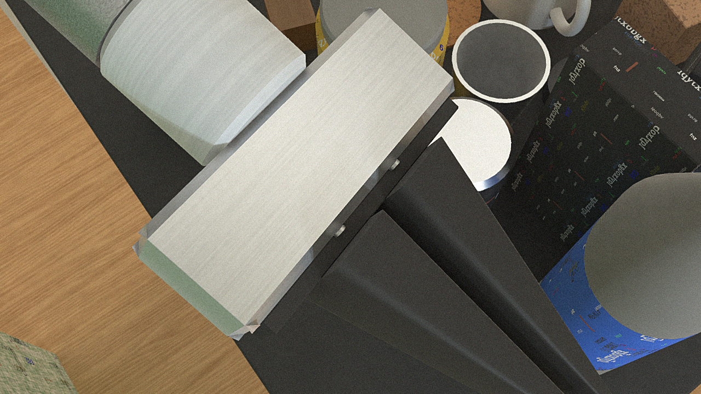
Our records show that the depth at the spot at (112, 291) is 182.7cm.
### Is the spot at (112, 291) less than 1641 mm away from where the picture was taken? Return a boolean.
False

